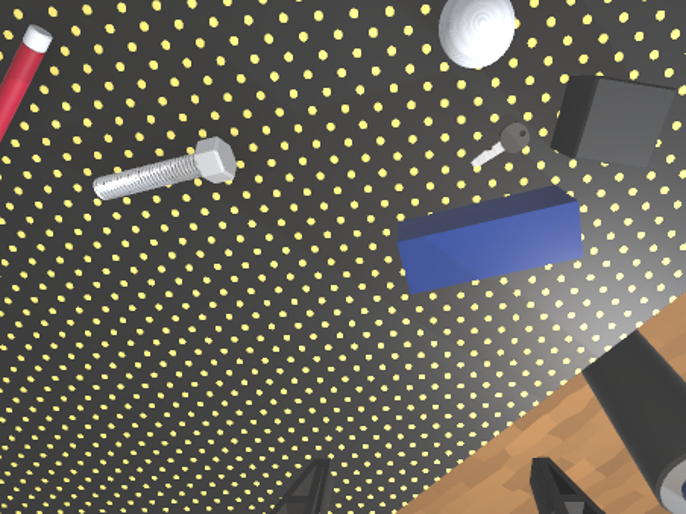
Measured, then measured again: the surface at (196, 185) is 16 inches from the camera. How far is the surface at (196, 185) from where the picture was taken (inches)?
16
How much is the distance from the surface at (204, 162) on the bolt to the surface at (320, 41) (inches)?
5.3
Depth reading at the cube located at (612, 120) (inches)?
11.1
